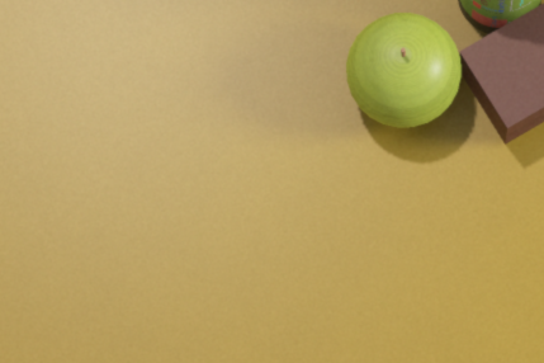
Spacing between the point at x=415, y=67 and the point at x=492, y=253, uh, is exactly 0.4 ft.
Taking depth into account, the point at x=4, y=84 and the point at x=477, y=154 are 0.9 ft apart.
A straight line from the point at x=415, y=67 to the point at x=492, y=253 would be 0.4 ft long.
